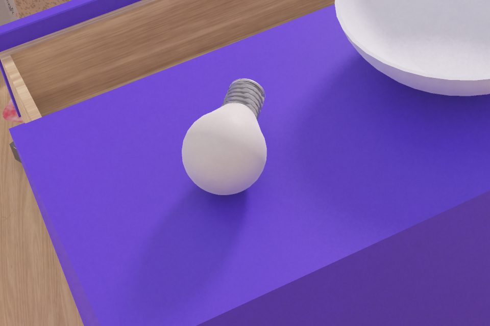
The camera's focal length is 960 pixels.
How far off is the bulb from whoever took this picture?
58 centimetres.

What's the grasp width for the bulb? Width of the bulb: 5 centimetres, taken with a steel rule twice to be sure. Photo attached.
5 centimetres.

